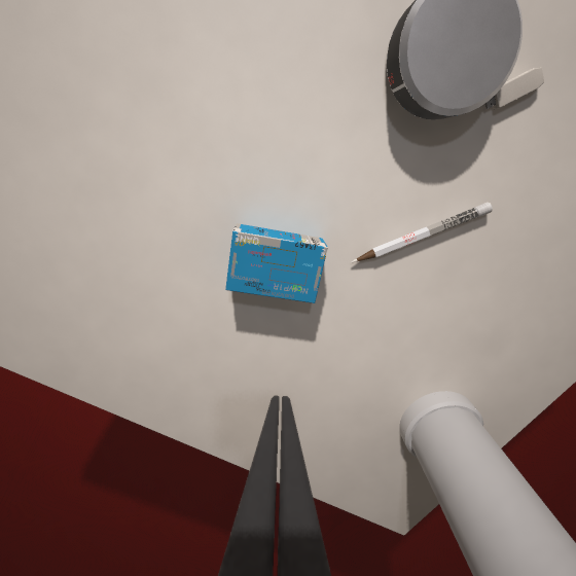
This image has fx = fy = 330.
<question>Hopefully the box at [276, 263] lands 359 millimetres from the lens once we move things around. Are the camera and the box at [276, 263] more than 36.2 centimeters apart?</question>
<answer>No.</answer>
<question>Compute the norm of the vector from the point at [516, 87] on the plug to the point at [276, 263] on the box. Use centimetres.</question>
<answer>I'd say 23.3 centimeters.</answer>
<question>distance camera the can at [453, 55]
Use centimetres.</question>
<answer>Roughly 22.4 centimeters from the viewpoint.</answer>
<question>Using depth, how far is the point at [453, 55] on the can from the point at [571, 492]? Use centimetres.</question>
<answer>~223.9 centimeters</answer>
